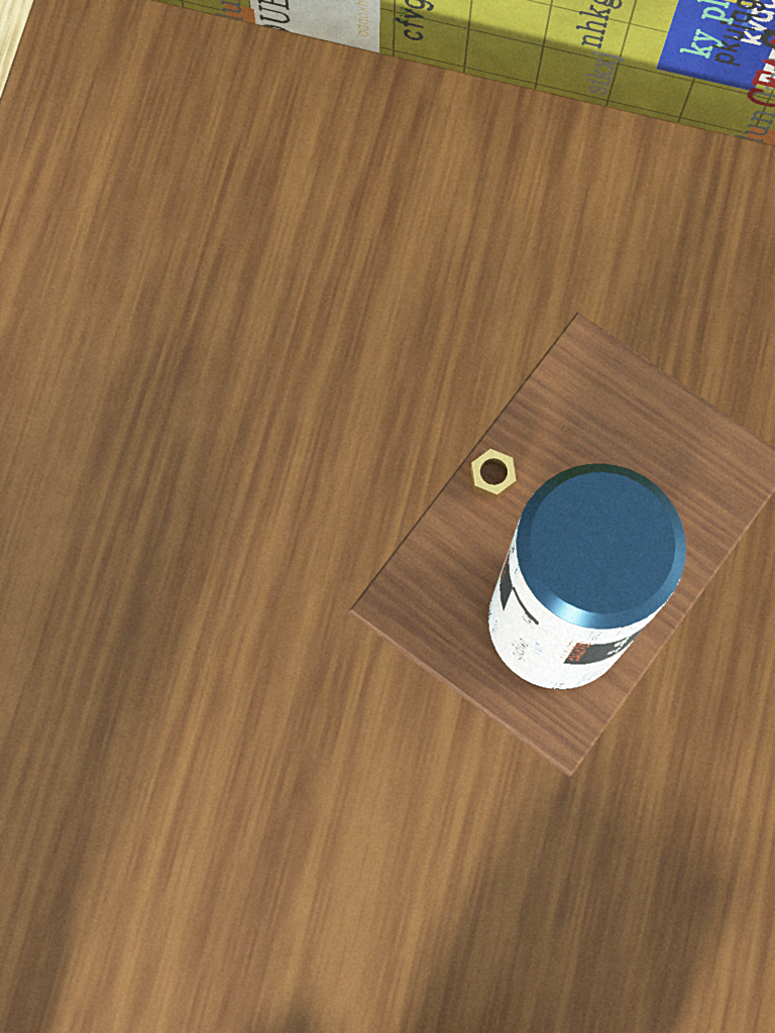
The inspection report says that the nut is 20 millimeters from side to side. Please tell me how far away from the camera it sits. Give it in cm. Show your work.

Real size = 2.0 cm, as given
Opposite edges: (472, 477), (513, 471)
Apparent size = sqrt((513 - 472)**2 + (477 - 471)**2) = 41 px
Focal length ~ 1710 px
Depth = focal length * real size / apparent size = 1710 * 2.0 / 41 = 83.4 cm
